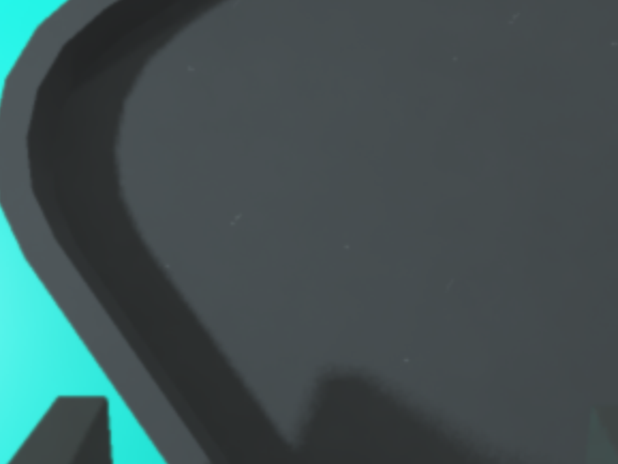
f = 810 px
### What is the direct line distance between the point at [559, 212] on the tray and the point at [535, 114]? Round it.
2 centimeters.

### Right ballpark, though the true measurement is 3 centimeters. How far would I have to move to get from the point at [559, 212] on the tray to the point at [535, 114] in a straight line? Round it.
3 centimeters.

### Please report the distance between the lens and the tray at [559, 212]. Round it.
23 centimeters.

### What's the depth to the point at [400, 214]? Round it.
23 centimeters.

